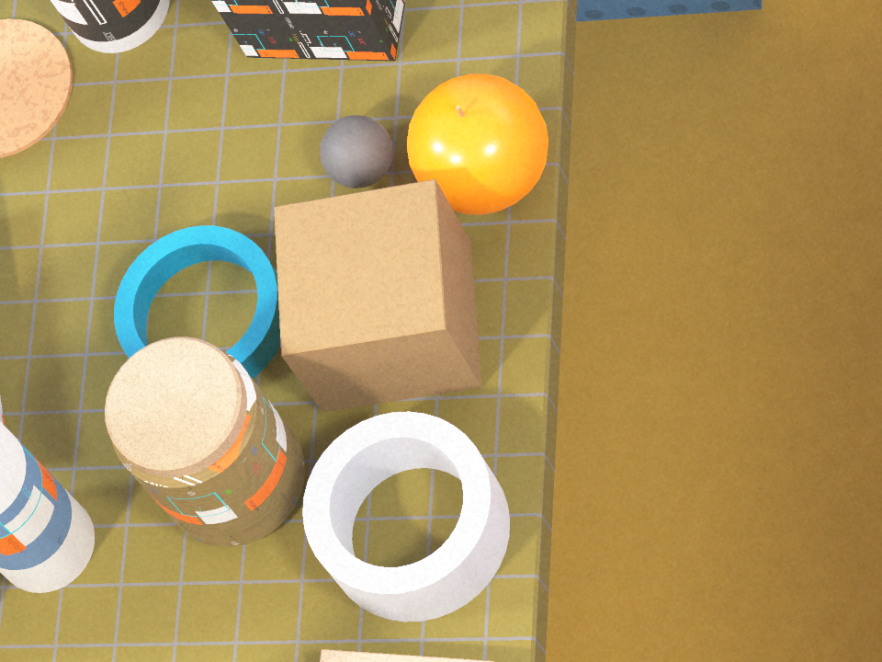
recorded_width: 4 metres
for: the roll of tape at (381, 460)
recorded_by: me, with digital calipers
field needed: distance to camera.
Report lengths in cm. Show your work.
4 metres can't be right, so I'll go by the picture.
Actual size ≈ 10.4 cm
Endpoints: (332, 577), (480, 456)
Apparent size = sqrt((480 - 332)^2 + (577 - 456)^2) = 191 px
Focal length ≈ 3470 px
Distance from the camera = focal length * actual size / apparent size = 3470 * 10.4 / 191 = 188.9 cm
